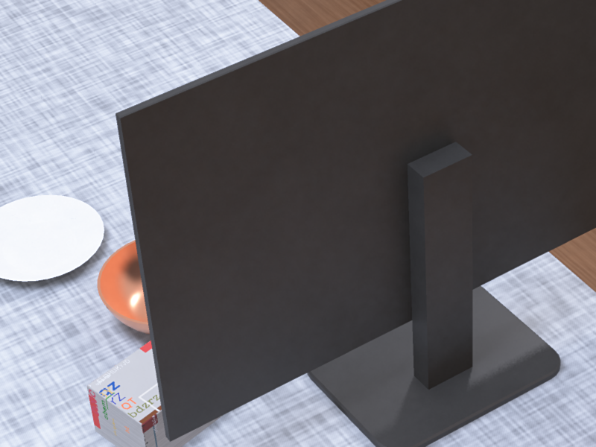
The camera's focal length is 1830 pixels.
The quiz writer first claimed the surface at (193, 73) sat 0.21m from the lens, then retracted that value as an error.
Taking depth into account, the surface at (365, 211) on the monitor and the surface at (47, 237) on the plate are 0.51m apart.
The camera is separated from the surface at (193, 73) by 2.29m.
